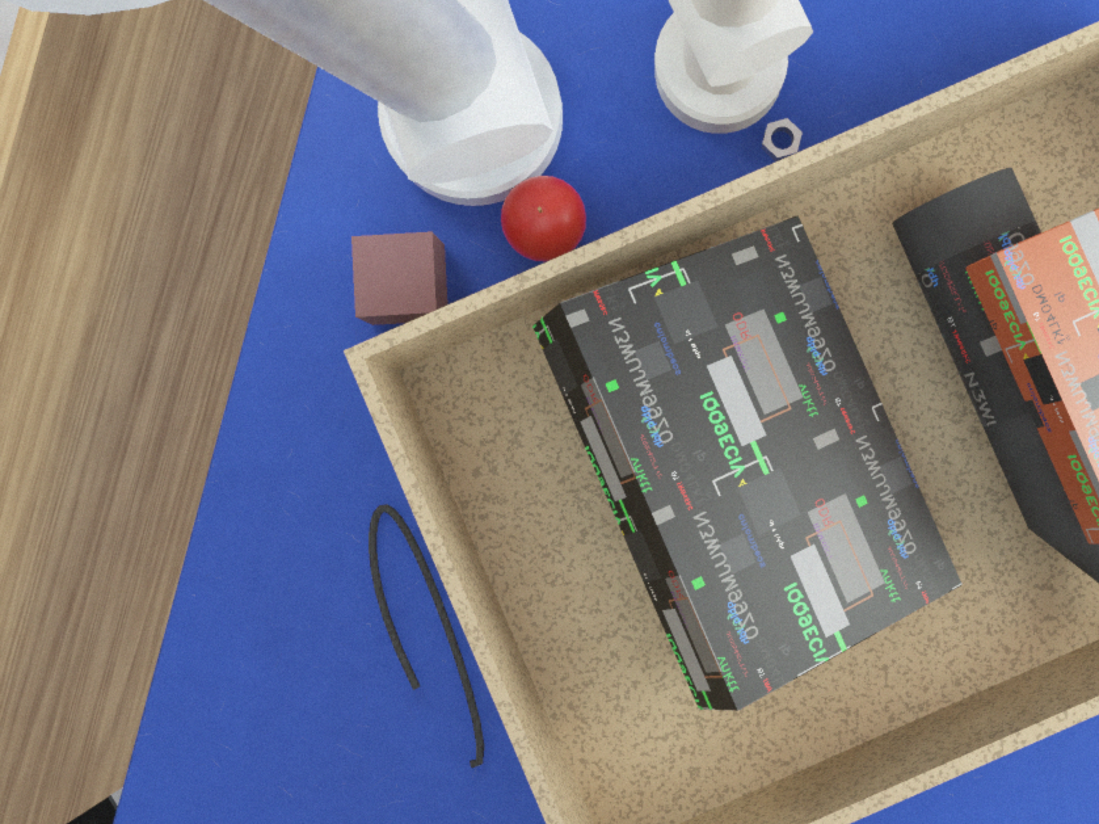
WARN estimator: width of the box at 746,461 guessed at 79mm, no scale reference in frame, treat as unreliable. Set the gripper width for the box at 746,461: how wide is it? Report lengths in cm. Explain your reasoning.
Depth ≈ 85.2 cm
Edge pixels: (617, 520), (880, 403)
Size in pixels = sqrt((880 - 617)^2 + (520 - 403)^2) = 288 px
Focal length ≈ 1280 px
Physical size = depth * size in pixels / focal length = 85.2 * 288 / 1280 = 19.2 cm
